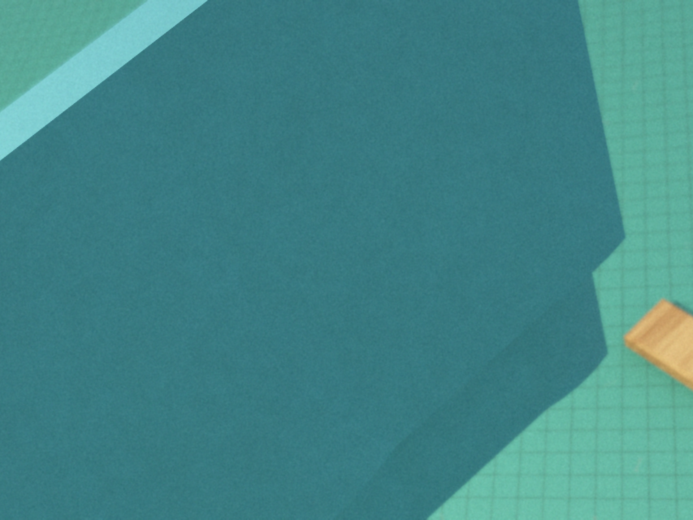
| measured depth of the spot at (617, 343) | 23 inches. |
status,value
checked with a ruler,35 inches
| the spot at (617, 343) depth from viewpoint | 35 inches. |
